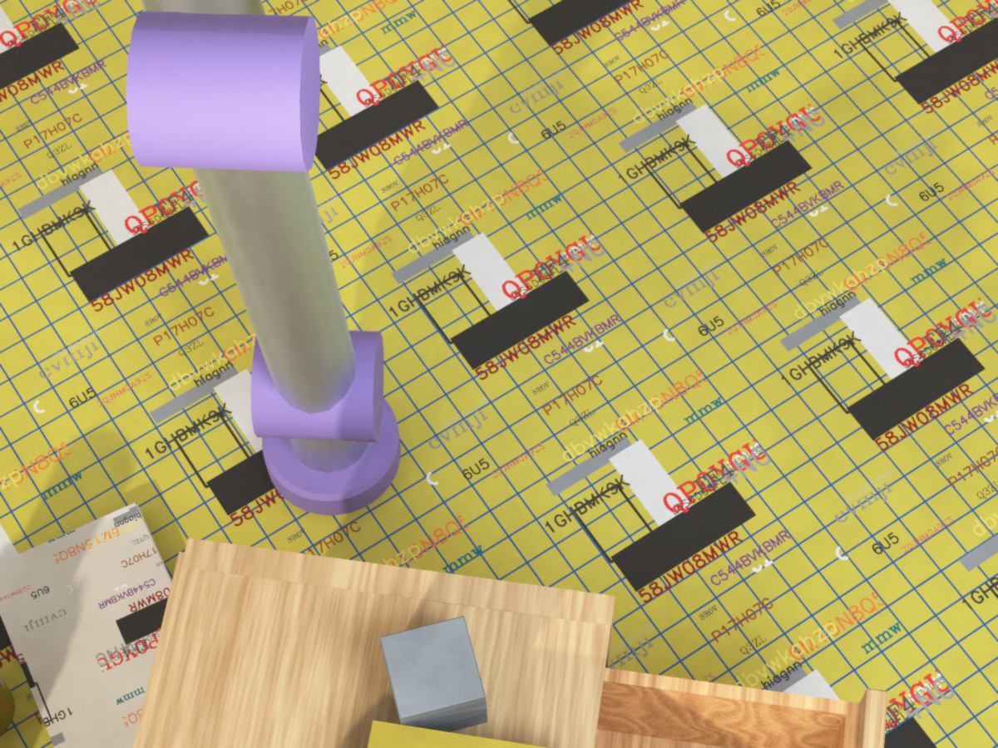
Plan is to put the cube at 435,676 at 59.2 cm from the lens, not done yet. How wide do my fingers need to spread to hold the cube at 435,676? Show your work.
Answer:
Depth ≈ 111.2 cm
Edges: (392, 690), (477, 668)
Apparent span = √((477 − 392)² + (690 − 668)²) = 88 px
Focal length ≈ 2070 px
Physical span = depth × apparent span / focal length = 111.2 × 88 / 2070 = 4.7 cm
